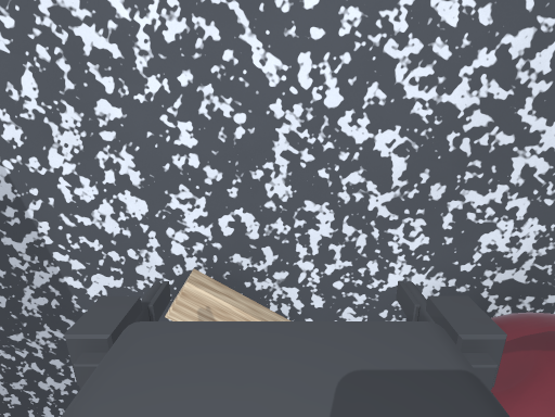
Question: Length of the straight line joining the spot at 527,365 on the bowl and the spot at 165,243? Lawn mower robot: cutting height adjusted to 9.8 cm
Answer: The direct distance between the spot at 527,365 on the bowl and the spot at 165,243 works out to 25.1 cm.

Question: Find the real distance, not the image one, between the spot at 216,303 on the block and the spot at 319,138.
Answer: The straight-line distance between the spot at 216,303 on the block and the spot at 319,138 is 11.1 cm.

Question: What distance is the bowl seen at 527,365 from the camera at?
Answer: Measured from the camera, the bowl seen at 527,365 is 20.7 cm away.

